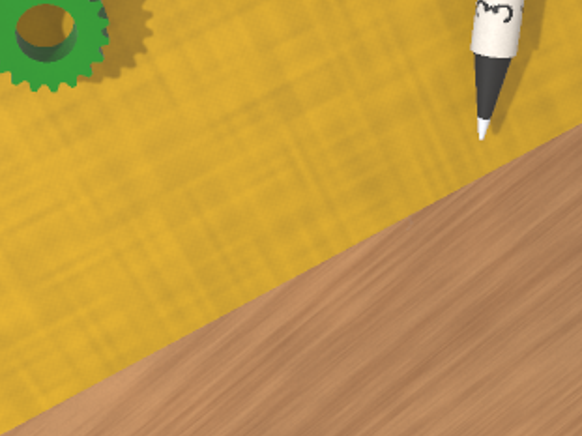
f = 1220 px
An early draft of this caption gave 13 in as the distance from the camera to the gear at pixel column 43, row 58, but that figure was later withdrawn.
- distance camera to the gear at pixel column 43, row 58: 11.4 in
